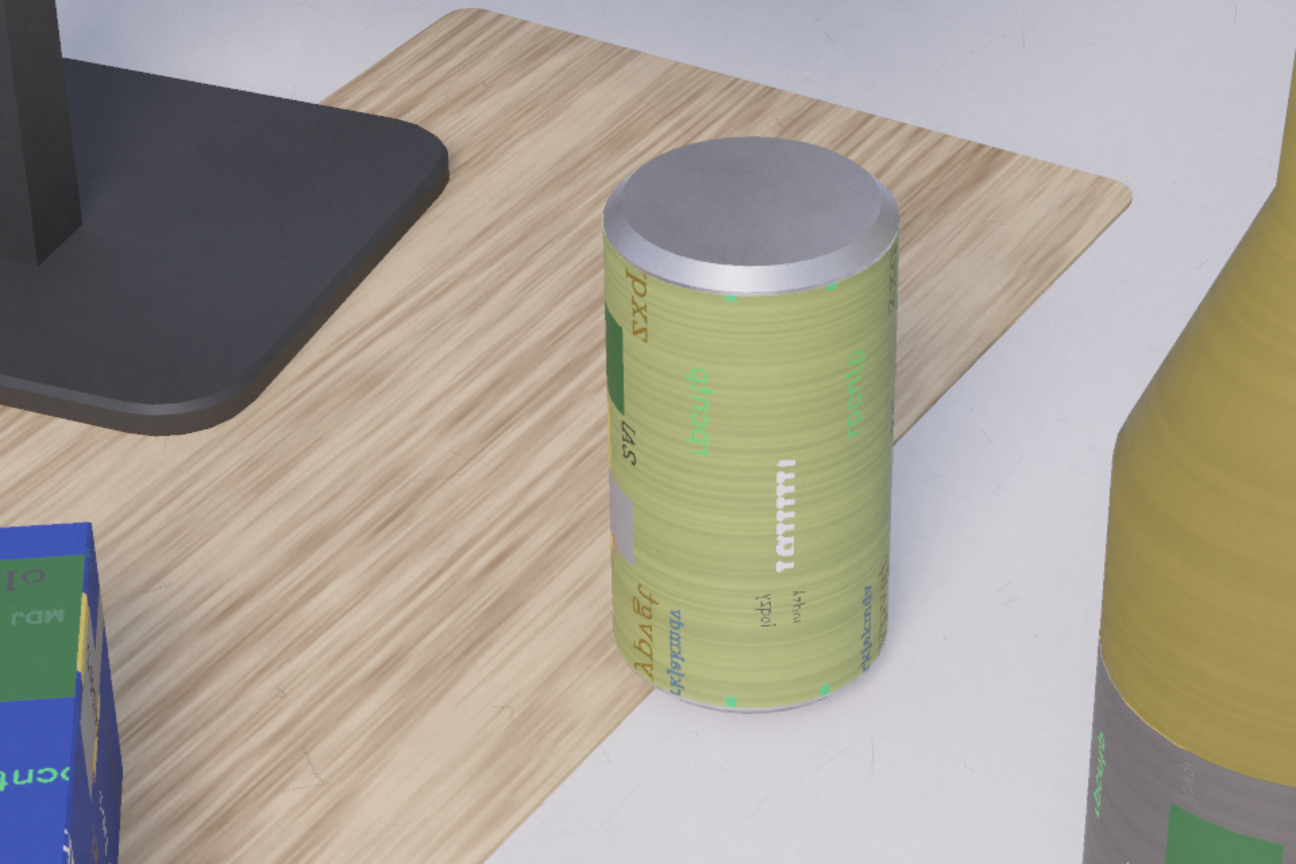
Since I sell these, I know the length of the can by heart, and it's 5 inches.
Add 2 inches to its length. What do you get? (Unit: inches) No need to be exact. 7 inches.
